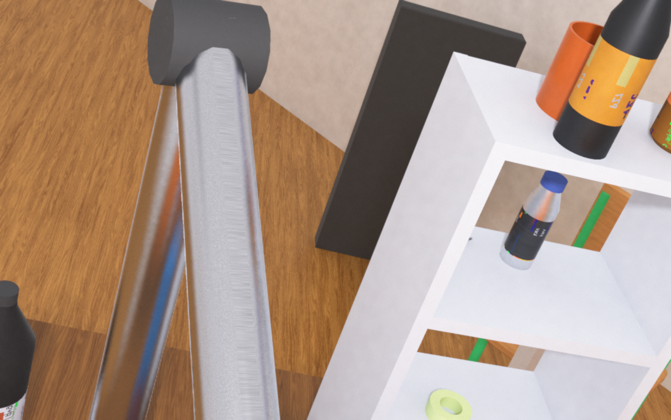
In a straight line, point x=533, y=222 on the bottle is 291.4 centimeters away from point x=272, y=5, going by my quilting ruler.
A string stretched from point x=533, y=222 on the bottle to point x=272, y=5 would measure 291.4 centimeters.
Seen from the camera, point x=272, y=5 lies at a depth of 376.6 centimeters.
